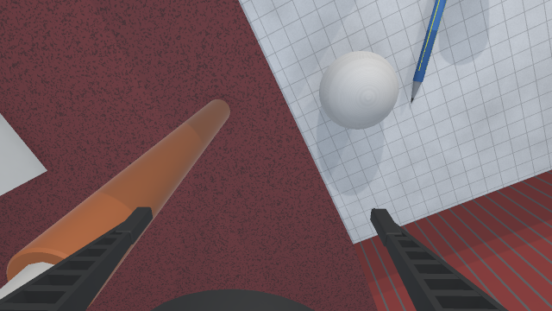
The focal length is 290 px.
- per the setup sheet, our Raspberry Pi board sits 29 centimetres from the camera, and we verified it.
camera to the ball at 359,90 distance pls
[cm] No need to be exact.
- 19 centimetres
